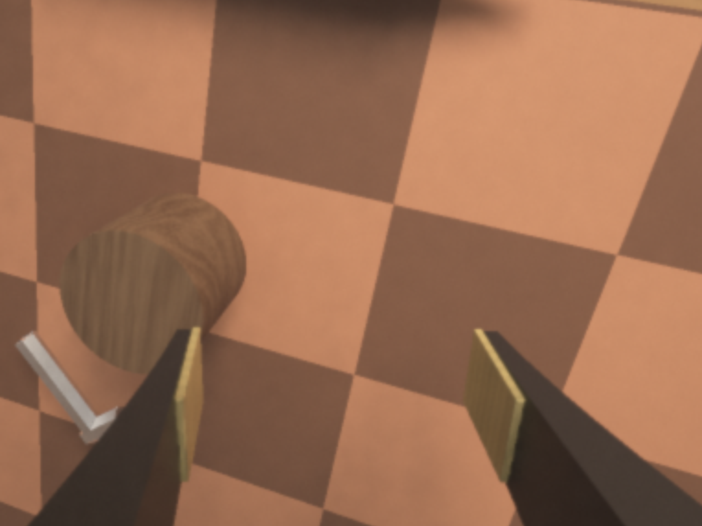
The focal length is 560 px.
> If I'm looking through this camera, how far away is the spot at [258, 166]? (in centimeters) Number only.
15
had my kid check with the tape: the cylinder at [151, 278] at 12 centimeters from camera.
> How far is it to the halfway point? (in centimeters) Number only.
6
